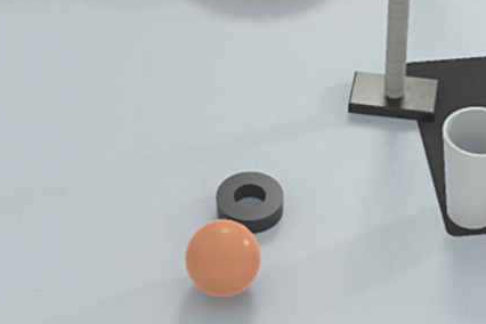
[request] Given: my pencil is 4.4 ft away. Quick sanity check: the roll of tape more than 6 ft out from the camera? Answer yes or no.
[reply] no
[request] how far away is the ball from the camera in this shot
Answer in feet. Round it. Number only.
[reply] 5
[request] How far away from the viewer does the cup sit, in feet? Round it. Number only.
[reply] 5
